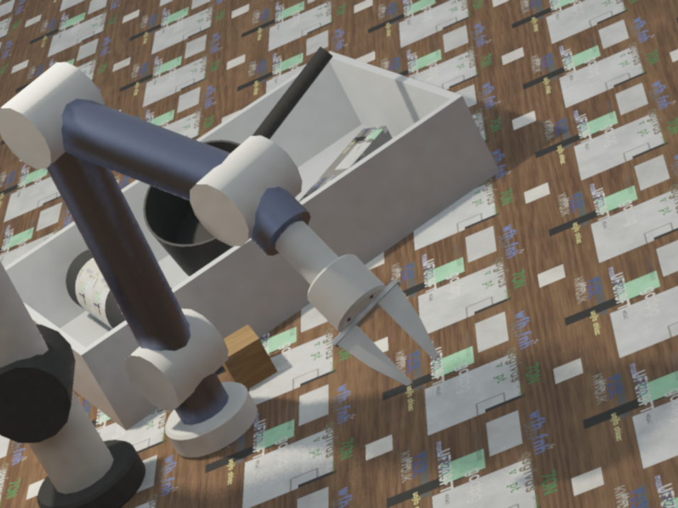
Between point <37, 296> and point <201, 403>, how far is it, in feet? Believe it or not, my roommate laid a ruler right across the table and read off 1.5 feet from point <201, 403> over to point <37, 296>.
1.5
